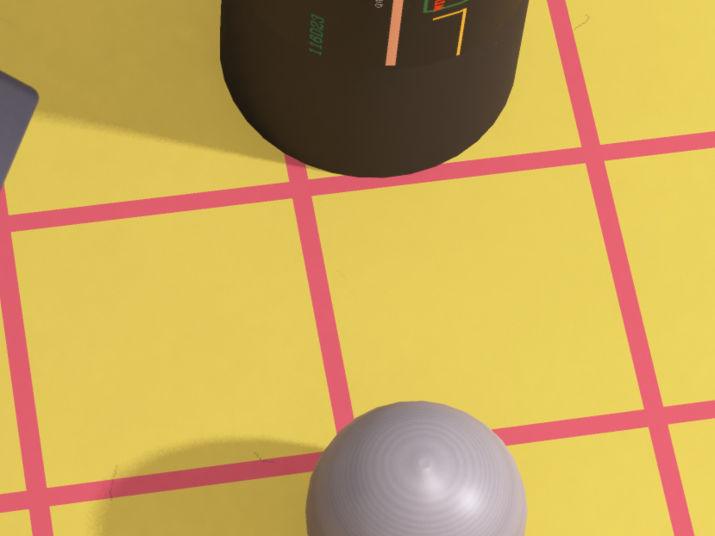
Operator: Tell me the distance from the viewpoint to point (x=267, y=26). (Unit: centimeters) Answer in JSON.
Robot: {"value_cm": 62}
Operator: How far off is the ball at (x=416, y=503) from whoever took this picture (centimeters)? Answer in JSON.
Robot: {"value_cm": 57.5}
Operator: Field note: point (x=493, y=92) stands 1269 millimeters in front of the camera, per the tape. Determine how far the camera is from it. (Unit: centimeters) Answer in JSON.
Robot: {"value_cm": 126.9}
